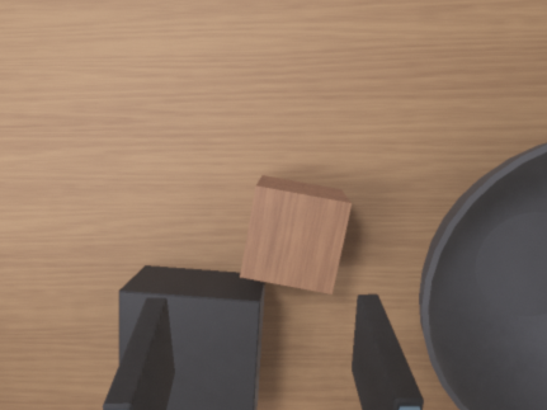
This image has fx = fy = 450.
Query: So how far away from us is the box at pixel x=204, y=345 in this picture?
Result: 246 mm.
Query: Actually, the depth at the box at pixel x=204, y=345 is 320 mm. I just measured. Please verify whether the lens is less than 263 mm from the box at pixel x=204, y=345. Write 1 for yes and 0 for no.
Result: 0
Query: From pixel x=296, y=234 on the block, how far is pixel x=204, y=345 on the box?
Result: 105 mm.
